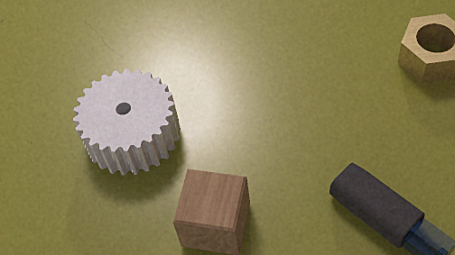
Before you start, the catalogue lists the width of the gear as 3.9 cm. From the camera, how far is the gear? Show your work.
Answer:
Physical size ≈ 3.9 cm (given)
Endpoints: (79, 136), (175, 107)
Size in the image = √((175 - 79)² + (136 - 107)²) = 100 px
Focal length ≈ 700 px
Depth = focal length × physical size / size in the image = 700 × 3.9 / 100 = 27.3 cm
